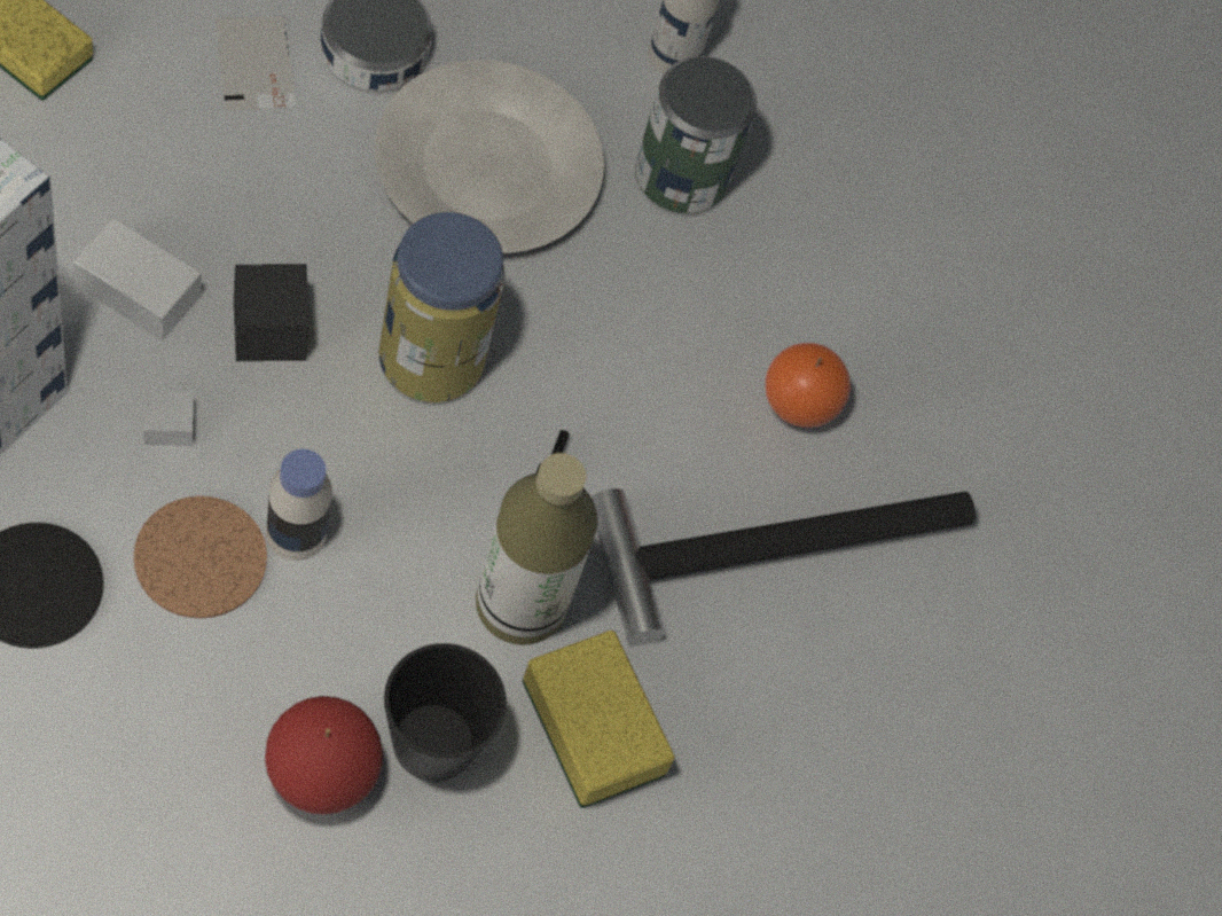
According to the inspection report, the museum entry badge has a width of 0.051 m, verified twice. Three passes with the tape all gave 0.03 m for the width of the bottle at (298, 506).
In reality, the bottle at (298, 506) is 0.03 m wide.
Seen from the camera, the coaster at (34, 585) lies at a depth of 1.19 m.
